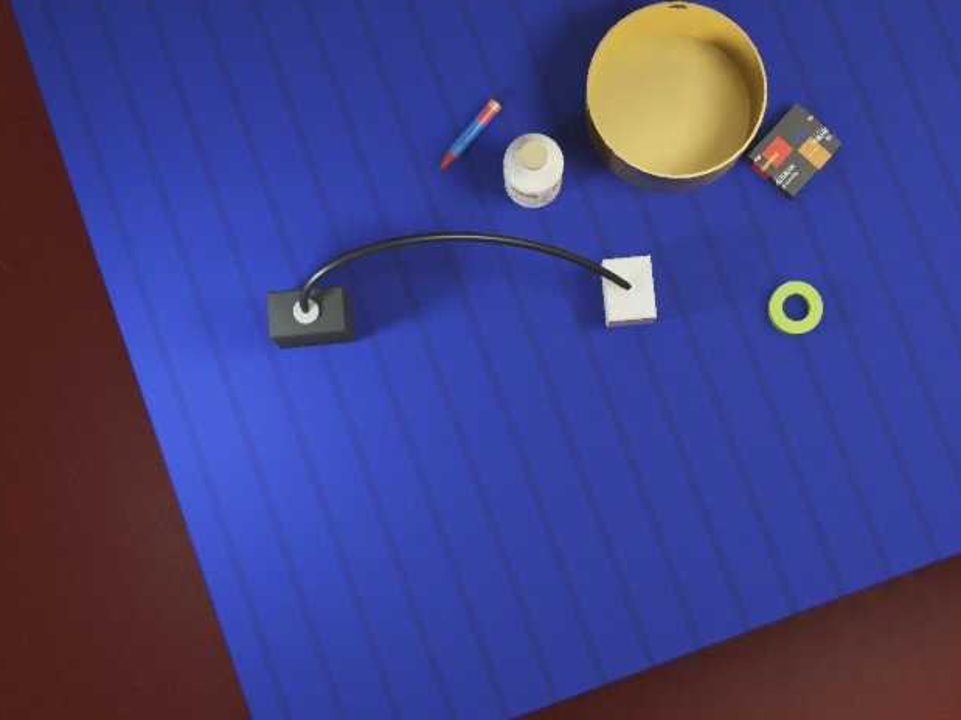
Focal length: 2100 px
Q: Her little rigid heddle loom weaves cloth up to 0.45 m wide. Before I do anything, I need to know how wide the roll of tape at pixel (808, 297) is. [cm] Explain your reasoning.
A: Depth ≈ 238.8 cm
Edges: (769, 308), (822, 308)
Size in the image = 822 - 769 = 53 px
Real size = depth × size in the image / focal length = 238.8 × 53 / 2100 = 6.0 cm
